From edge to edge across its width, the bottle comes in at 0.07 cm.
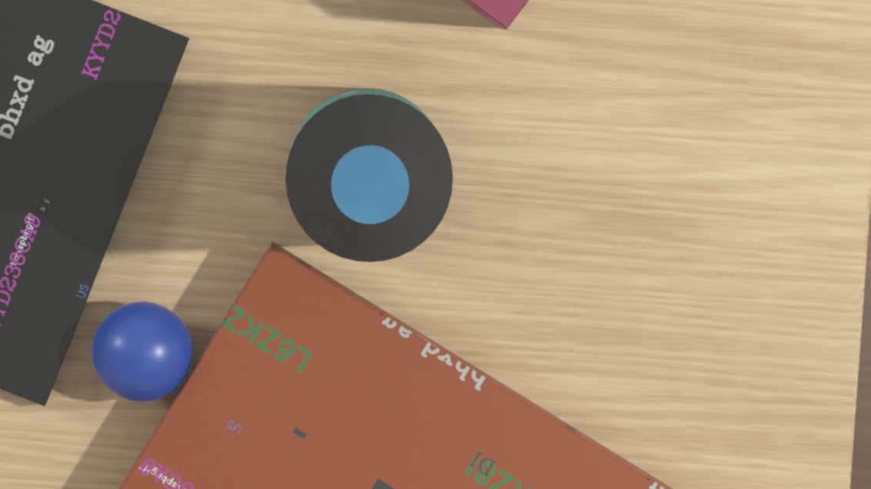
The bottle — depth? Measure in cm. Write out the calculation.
0.07 cm can't be right, so I'll go by the picture.
Real size ≈ 6.6 cm
Endpoints: (293, 212), (441, 138)
Size in pixels = sqrt((441 - 293)^2 + (212 - 138)^2) = 165 px
Focal length ≈ 4080 px
Distance = focal length * real size / size in pixels = 4080 * 6.6 / 165 = 163.2 cm
